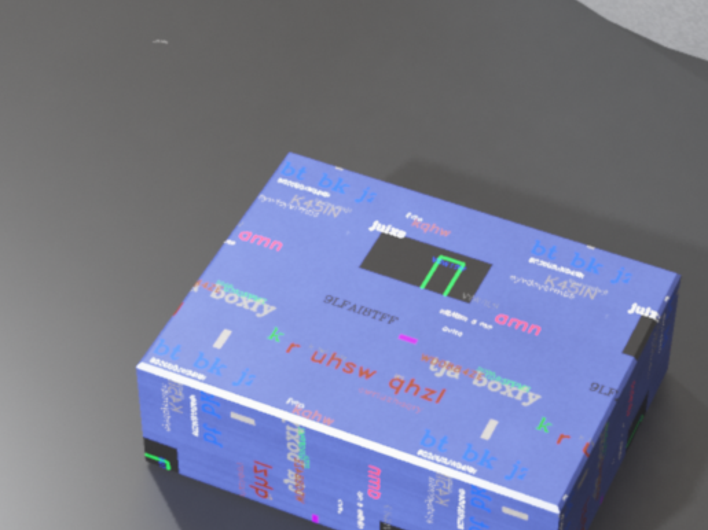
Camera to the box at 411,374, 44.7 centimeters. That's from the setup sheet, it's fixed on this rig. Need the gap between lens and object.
From what you told me, 44.7 centimeters.
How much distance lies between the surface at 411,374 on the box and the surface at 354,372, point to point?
Straight line: 1.1 centimeters.
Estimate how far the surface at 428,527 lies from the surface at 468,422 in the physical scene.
2.2 centimeters
